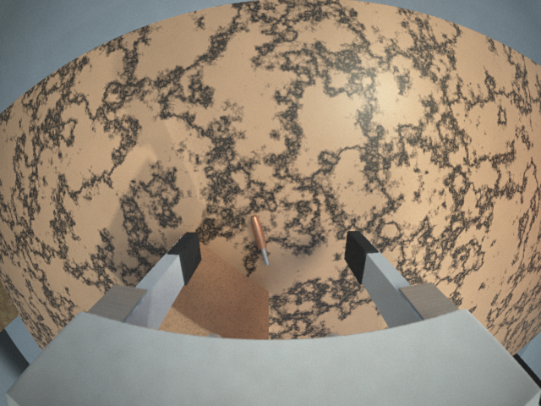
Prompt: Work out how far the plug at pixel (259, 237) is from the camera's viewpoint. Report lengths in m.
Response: 0.192 m

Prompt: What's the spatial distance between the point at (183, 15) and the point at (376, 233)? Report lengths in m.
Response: 0.266 m

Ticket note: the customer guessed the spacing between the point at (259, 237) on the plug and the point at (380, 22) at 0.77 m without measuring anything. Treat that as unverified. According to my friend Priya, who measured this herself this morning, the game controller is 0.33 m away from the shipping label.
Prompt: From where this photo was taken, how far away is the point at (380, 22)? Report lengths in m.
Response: 0.151 m

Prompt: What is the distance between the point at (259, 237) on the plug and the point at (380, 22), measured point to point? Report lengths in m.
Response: 0.225 m

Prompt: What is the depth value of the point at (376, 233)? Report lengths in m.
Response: 0.201 m

